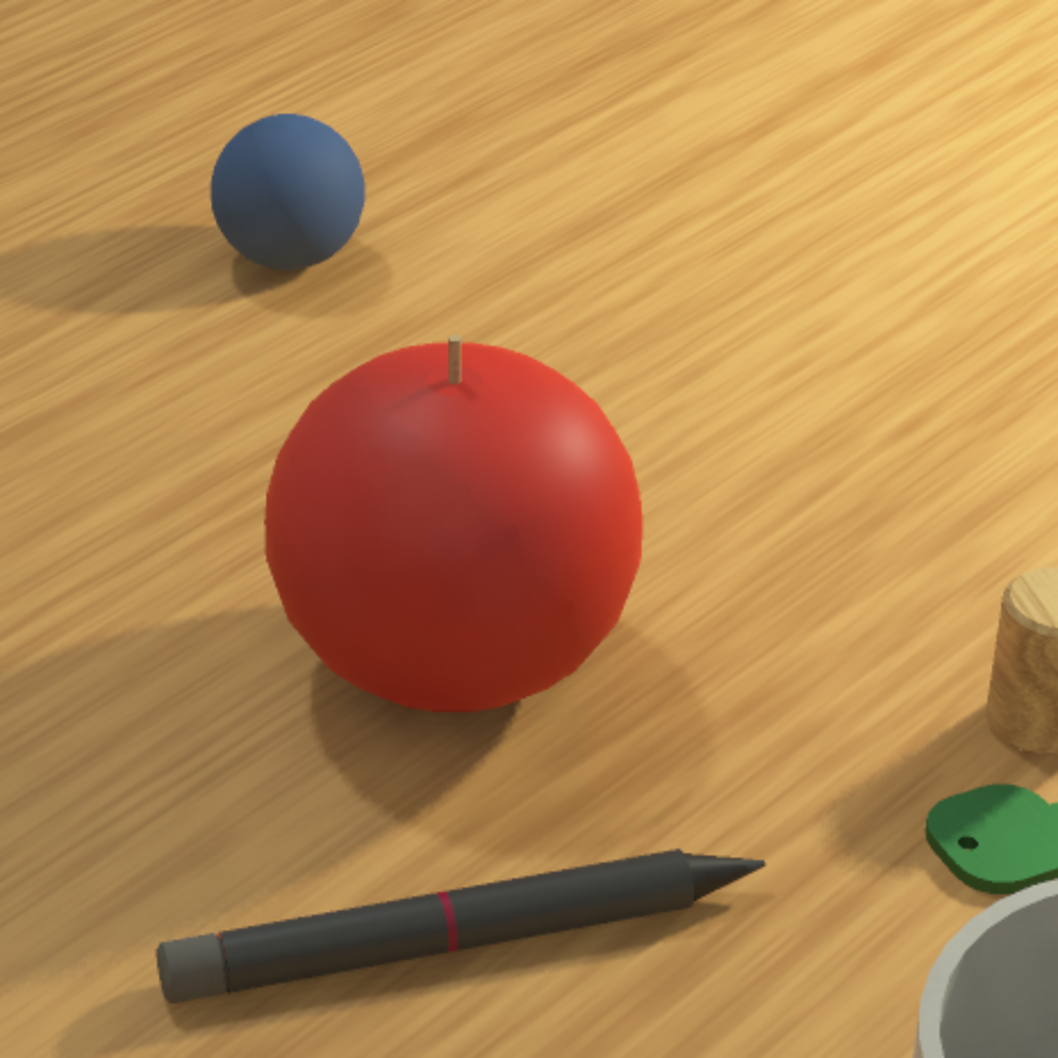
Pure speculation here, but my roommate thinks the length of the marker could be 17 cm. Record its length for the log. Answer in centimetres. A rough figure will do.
12
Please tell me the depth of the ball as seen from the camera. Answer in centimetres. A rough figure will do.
74
